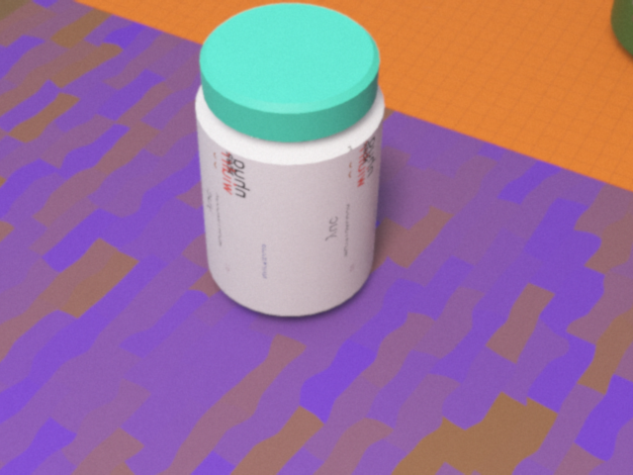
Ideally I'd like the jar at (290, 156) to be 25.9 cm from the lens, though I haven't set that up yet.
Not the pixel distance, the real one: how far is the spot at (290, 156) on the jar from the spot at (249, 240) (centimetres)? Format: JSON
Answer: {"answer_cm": 4}
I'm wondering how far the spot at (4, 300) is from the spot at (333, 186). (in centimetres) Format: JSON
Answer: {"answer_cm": 13.4}
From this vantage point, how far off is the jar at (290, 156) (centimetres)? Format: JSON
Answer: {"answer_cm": 34}
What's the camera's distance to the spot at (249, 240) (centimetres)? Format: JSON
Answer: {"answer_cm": 36.8}
